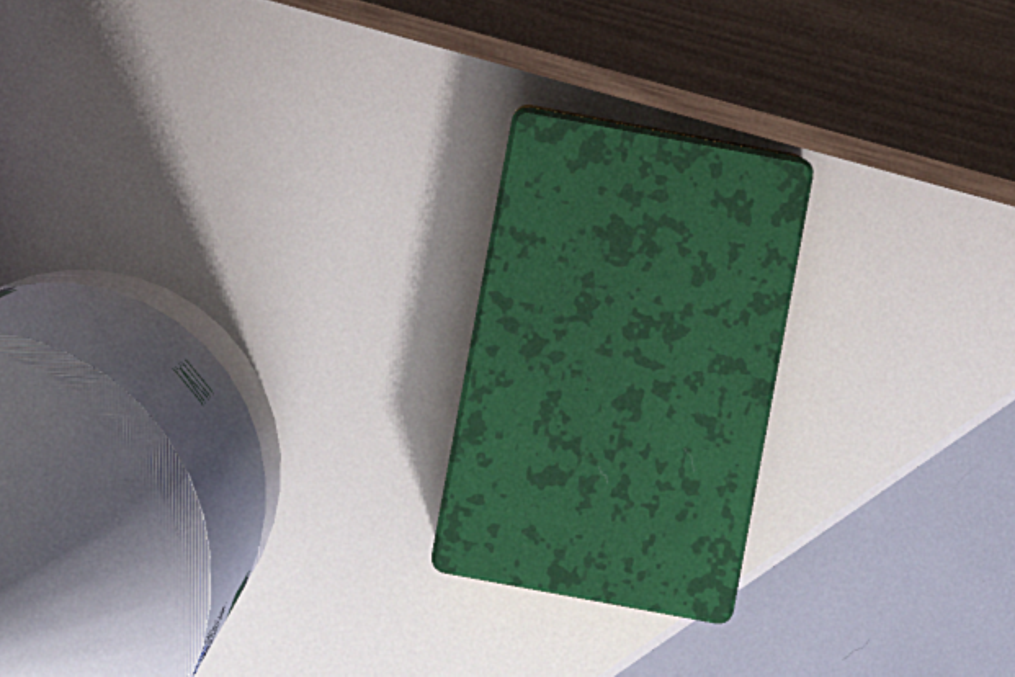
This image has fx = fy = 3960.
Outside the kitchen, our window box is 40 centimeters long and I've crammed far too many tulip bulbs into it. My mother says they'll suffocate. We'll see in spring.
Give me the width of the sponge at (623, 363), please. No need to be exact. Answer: 6 centimeters
